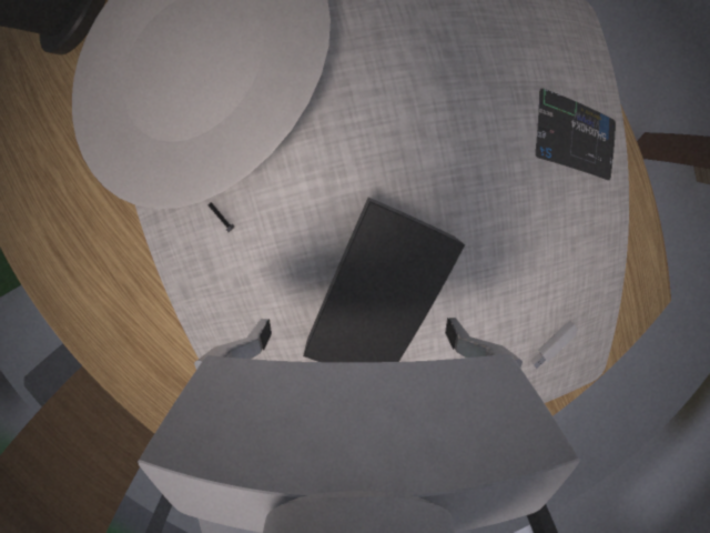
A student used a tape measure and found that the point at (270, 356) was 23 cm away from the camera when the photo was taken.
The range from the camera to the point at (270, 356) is 23 cm.
